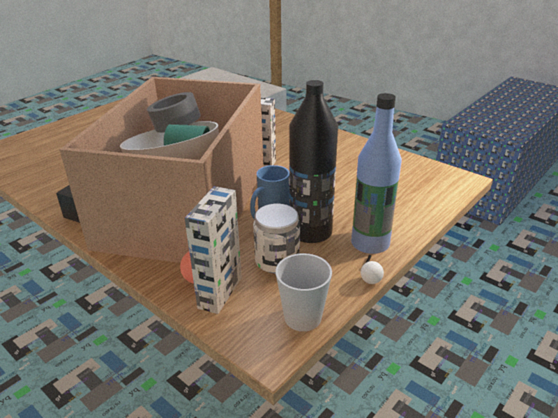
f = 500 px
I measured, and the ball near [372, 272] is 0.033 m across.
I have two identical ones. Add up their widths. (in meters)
0.066 m
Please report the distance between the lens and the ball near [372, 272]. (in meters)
Roughly 0.765 m
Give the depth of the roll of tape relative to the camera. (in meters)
Roughly 0.911 m
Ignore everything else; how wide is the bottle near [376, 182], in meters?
Roughly 0.064 m
